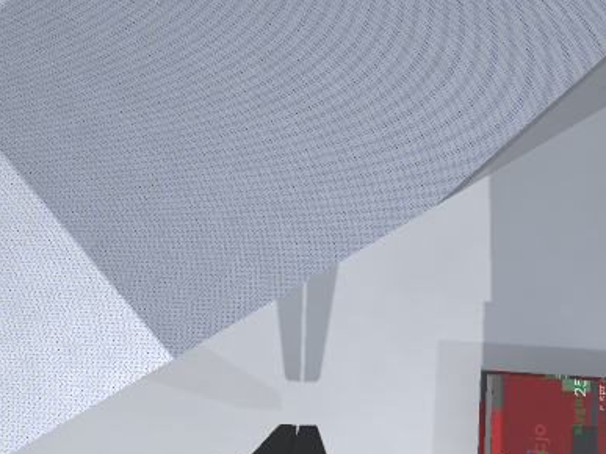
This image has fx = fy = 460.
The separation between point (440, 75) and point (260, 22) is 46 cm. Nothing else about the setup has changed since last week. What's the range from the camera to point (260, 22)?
121.2 cm
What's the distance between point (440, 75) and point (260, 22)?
46 cm
